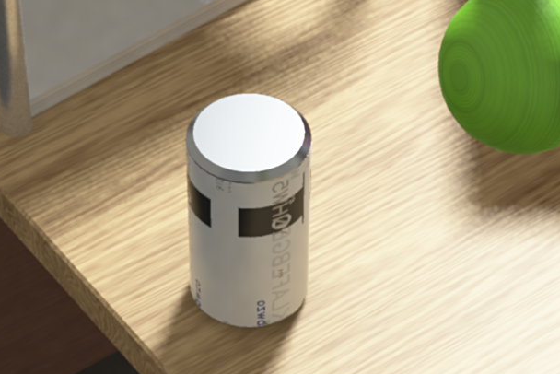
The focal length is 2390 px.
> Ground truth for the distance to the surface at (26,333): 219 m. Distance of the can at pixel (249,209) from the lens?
124 cm
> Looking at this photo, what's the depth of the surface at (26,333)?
I think there's been a mix-up: it looks like 219 cm, not 219 m.
